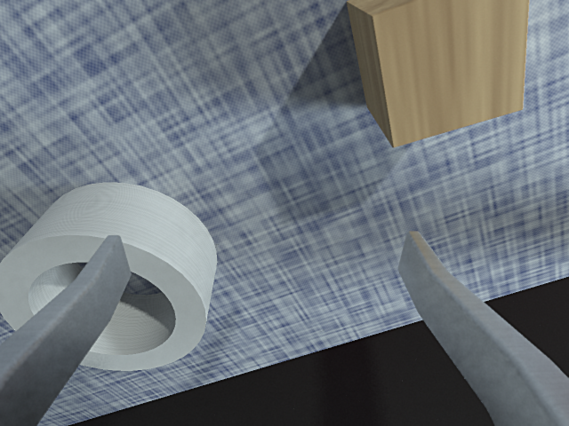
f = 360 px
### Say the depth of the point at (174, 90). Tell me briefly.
It's 17.7 cm away.

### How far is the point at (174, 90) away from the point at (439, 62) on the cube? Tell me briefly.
That's roughly 11.9 cm.

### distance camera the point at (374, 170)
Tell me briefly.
Roughly 20.5 cm.

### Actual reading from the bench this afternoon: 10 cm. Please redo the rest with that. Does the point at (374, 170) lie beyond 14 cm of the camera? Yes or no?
No

